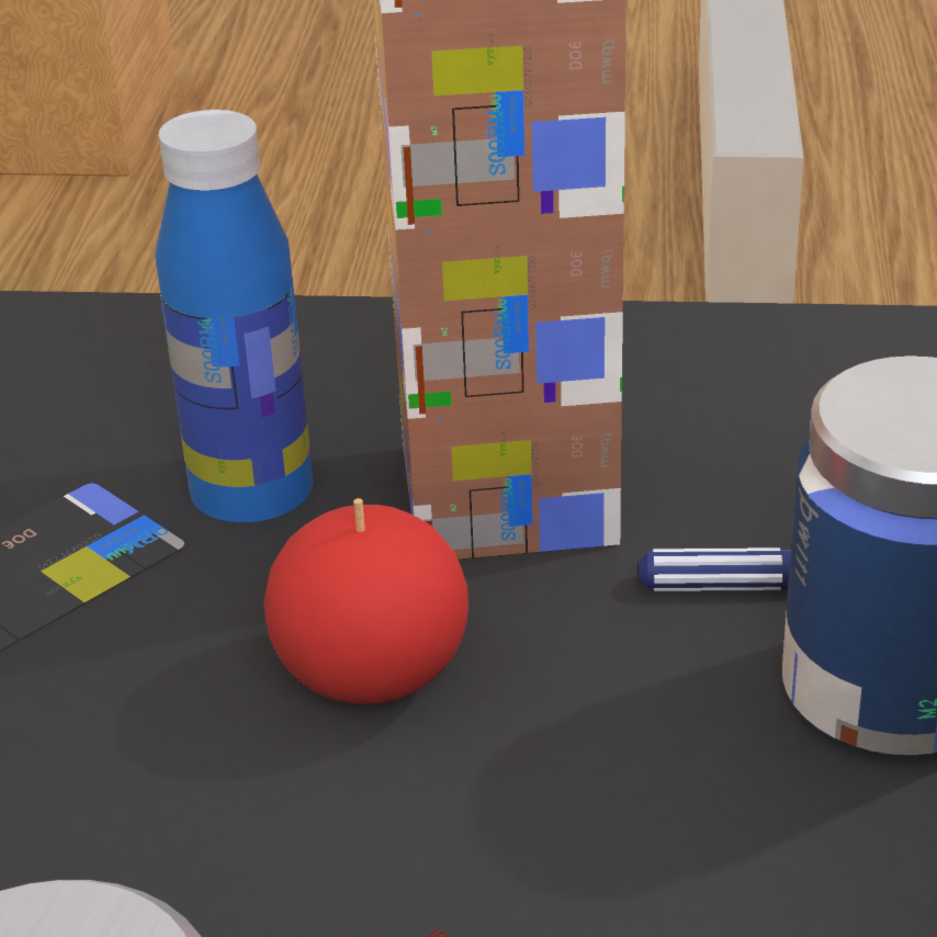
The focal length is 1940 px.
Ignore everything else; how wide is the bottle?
4.2 cm.
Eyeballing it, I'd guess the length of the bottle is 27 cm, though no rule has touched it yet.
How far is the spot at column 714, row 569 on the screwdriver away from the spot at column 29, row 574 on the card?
22.5 cm.
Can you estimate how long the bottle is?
14 cm.
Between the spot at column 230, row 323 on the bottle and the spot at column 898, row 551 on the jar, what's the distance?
23 cm.
